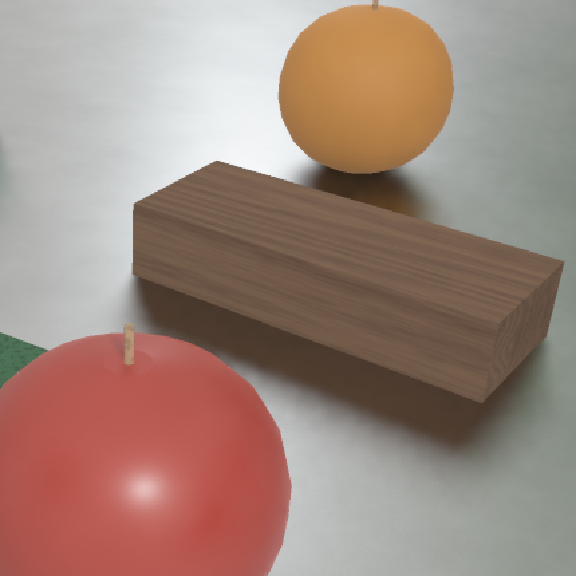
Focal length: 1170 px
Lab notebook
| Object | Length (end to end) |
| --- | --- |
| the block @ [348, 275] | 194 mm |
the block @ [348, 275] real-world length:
194 mm.
